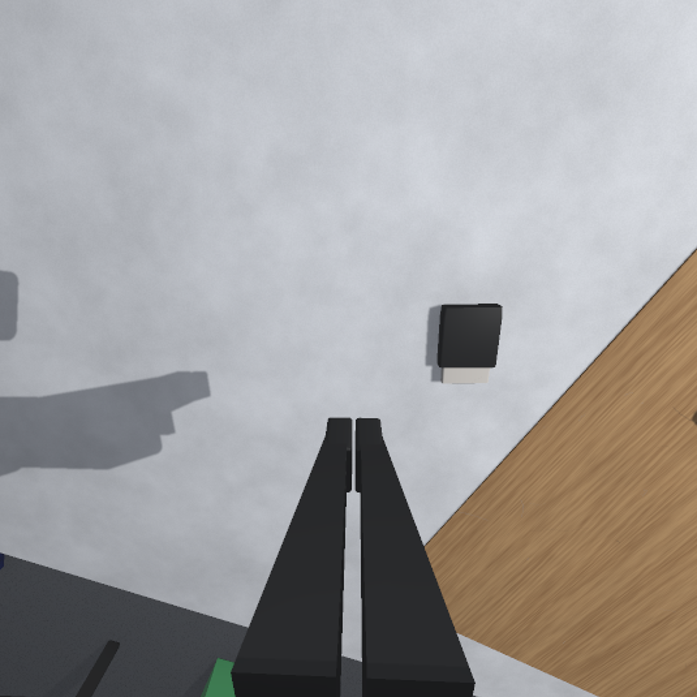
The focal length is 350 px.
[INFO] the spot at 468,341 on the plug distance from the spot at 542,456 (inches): 4.4
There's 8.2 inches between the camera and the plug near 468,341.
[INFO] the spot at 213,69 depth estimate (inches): 6.7
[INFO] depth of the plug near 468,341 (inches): 8.2
